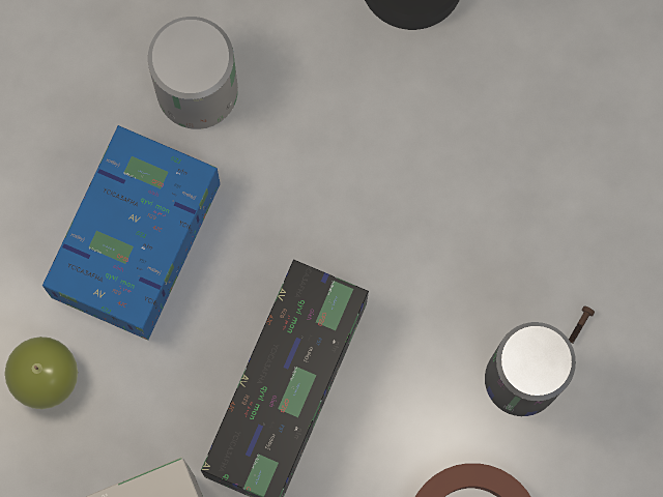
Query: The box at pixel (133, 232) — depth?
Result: 1.74 m from the camera.
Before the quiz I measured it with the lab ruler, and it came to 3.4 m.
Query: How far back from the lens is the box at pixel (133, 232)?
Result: According to the information above, 3.4 m.
